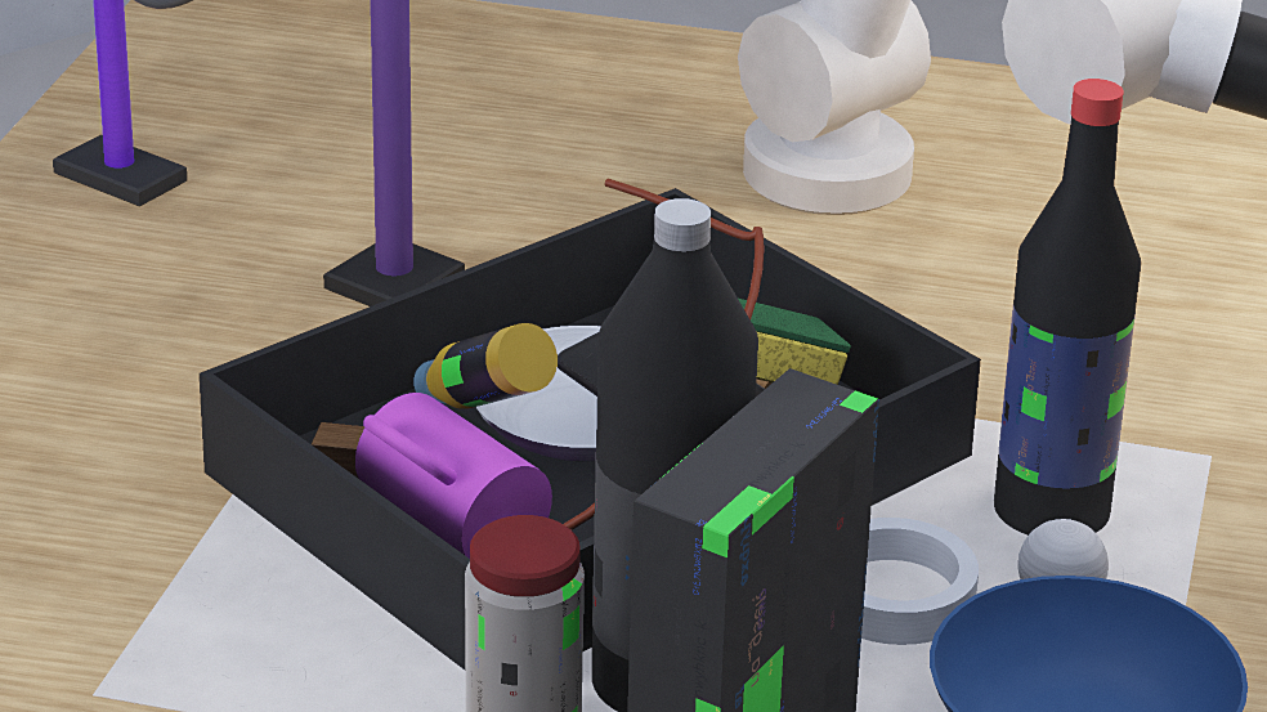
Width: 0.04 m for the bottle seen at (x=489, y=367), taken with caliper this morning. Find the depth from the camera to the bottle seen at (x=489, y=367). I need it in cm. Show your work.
Real size ≈ 4.0 cm (from the question)
Opposite edges: (476, 337), (494, 401)
Size in the image = √((494 − 476)² + (401 − 337)²) = 66 px
Focal length ≈ 2970 px
Depth = focal length × real size ÷ size in the image = 2970 × 4.0 ÷ 66 = 180.0 cm
